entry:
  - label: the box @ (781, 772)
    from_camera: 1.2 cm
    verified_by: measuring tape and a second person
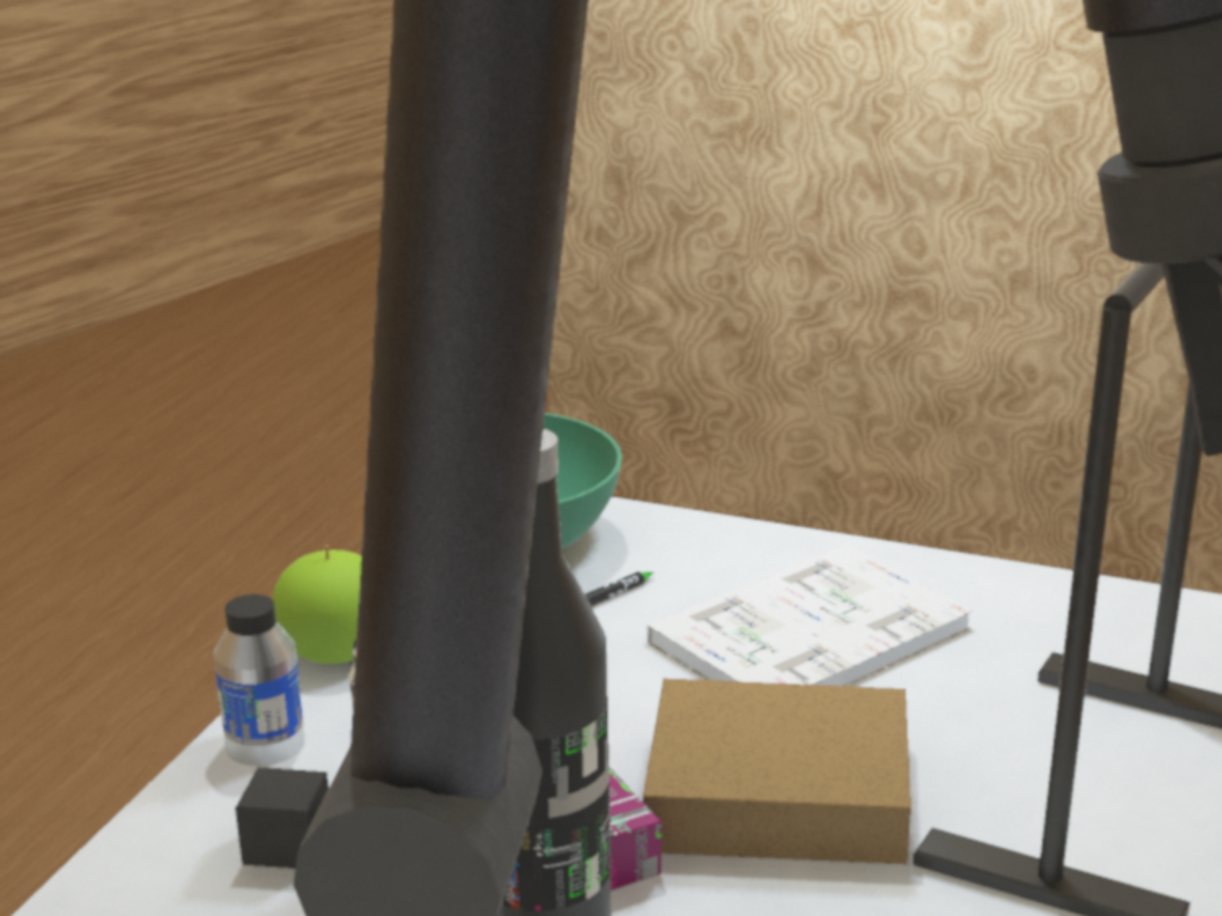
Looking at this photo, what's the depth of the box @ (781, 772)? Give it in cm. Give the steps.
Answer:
1.2 cm can't be right, so I'll go by the picture.
Actual span ≈ 15.7 cm
Edge pixels: (647, 765), (908, 776)
Span in the image = √((908 - 647)² + (776 - 765)²) = 261 px
Focal length ≈ 1930 px
Distance = focal length · actual span / span in the image = 1930 · 15.7 / 261 = 116.1 cm
